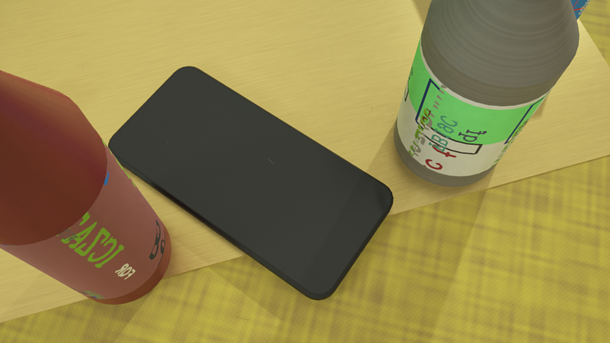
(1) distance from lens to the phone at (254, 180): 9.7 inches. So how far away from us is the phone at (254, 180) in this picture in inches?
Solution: 9.7 inches
